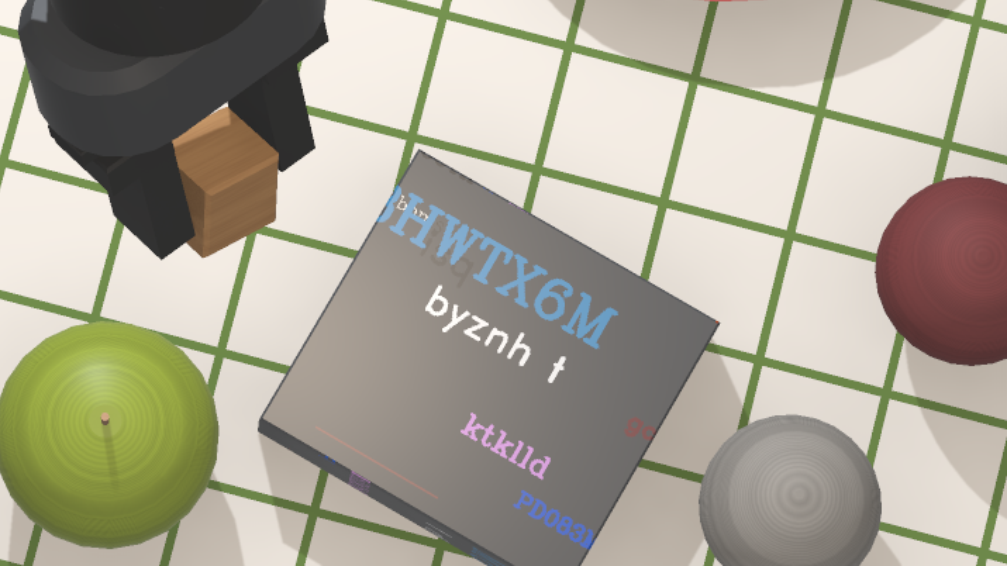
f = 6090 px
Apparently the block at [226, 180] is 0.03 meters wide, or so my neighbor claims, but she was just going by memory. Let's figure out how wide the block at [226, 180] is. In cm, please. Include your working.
Depth ≈ 180.8 cm
Opposite edges: (183, 186), (276, 173)
Apparent size = sqrt((276 - 183)^2 + (186 - 173)^2) = 94 px
Real size = depth * apparent size / focal length = 180.8 * 94 / 6090 = 2.8 cm
